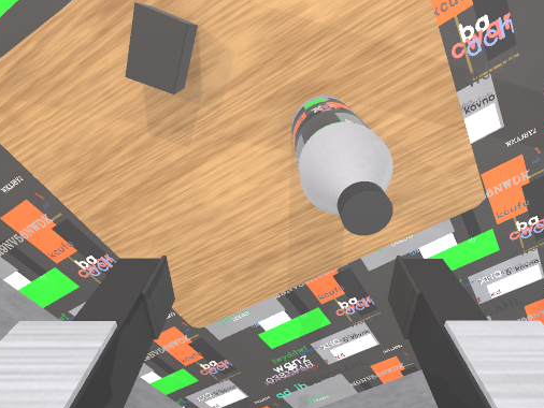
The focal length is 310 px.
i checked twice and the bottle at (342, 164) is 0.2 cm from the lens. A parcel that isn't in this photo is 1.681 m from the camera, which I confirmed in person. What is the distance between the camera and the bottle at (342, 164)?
About 0.199 m, going by the photo. Is 0.2 cm a typo?

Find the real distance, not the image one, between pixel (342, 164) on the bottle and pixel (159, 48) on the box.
Approx. 0.194 m.

